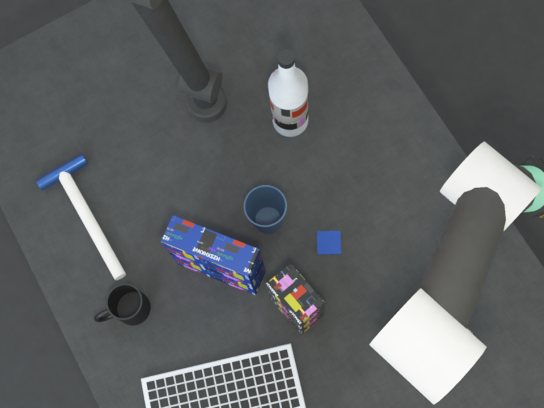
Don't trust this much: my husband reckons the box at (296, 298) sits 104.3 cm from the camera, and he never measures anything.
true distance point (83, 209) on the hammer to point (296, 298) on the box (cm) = 50.9
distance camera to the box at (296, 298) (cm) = 145.4
